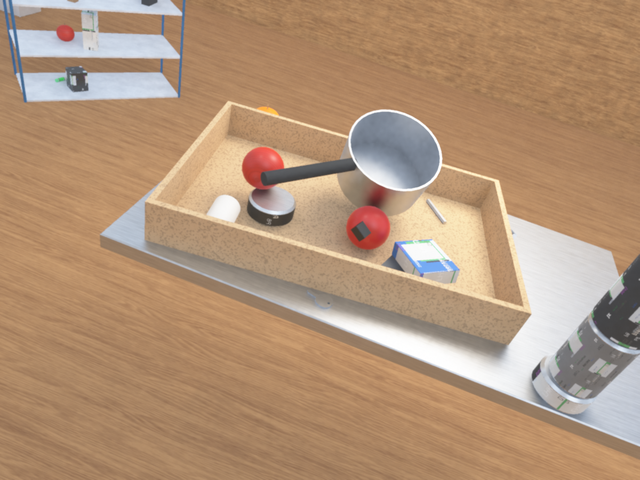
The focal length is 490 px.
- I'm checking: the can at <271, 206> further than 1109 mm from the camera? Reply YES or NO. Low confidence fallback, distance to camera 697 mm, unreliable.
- NO.
